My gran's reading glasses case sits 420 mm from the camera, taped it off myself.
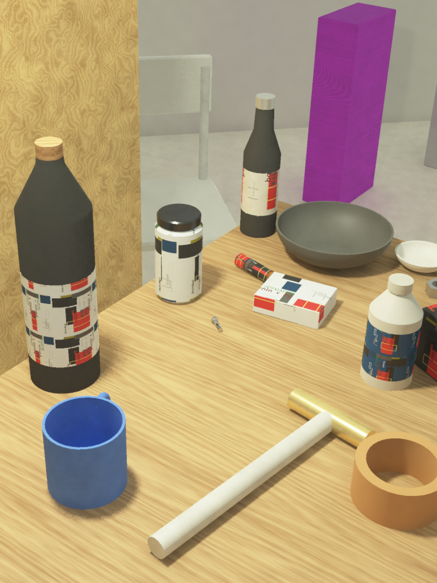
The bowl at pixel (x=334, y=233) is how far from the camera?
1450 mm
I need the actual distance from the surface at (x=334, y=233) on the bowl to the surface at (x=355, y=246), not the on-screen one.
47 mm
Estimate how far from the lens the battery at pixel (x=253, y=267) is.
1328 mm
